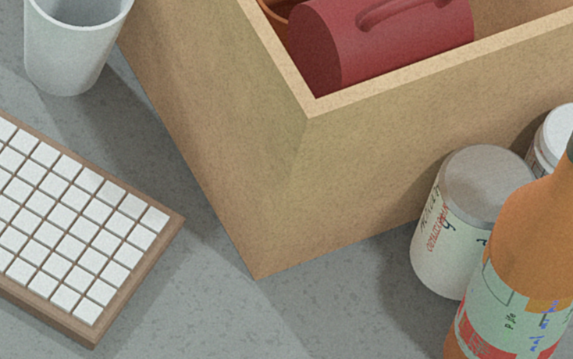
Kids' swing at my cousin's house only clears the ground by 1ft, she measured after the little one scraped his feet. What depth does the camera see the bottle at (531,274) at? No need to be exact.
8ft
